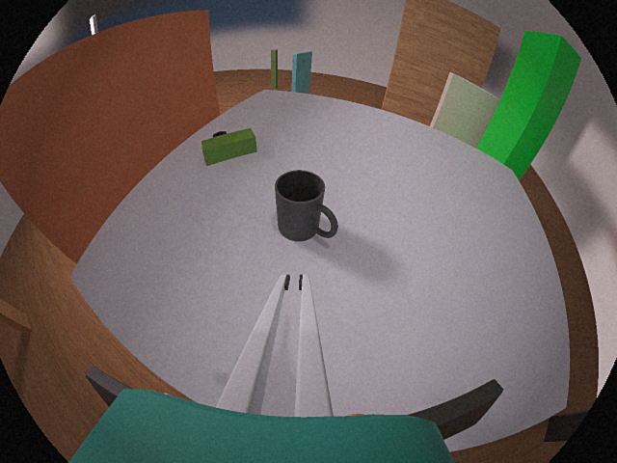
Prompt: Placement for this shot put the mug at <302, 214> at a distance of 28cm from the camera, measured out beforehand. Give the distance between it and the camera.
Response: 28cm

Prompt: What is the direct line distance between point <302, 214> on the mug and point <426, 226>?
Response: about 26.5cm

